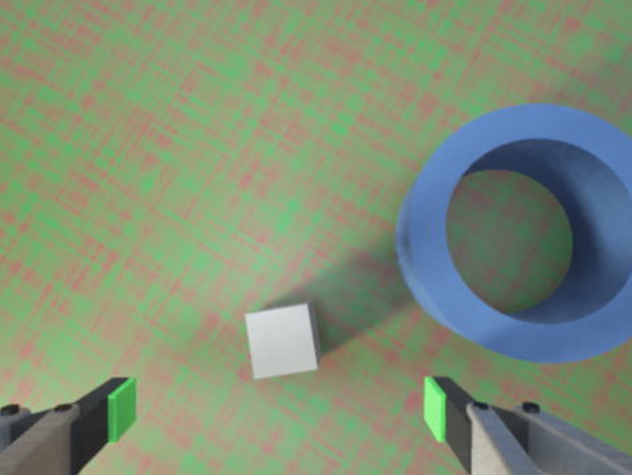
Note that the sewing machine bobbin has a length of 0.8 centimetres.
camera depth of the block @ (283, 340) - 18.3 centimetres
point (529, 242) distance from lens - 20.6 centimetres
